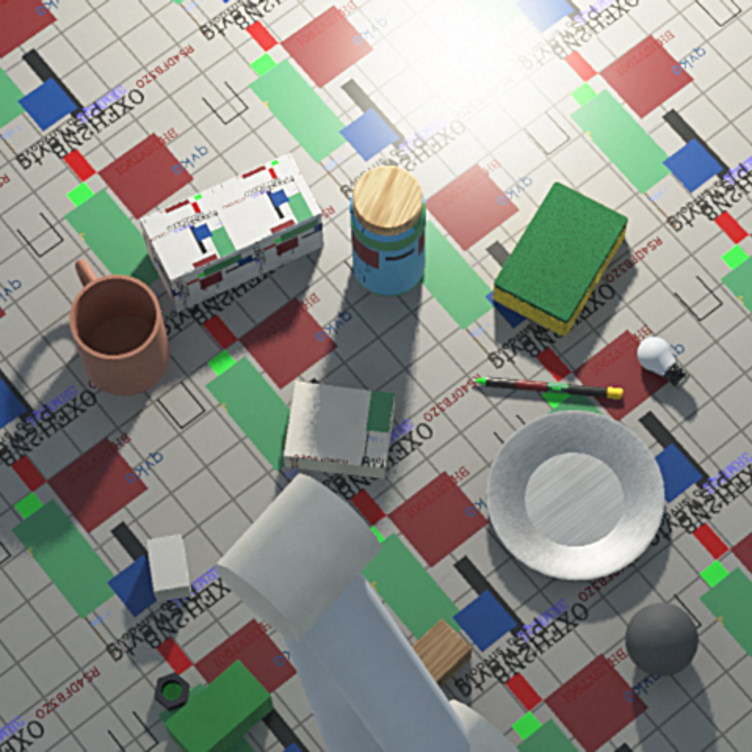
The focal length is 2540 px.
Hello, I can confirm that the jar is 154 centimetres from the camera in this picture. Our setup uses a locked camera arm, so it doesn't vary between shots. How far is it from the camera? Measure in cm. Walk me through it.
Depth = 154.0 cm (from the question)
No estimate is needed, so the answer is 154.0 cm.
